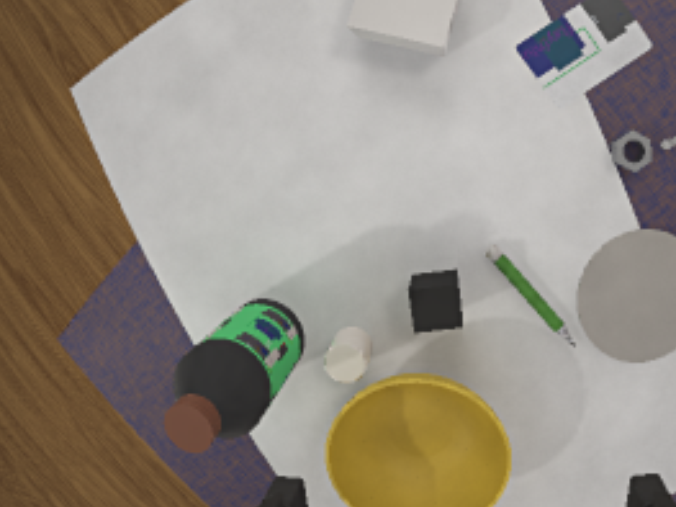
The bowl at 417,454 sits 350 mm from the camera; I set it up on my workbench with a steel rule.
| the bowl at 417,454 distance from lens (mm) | 350 |
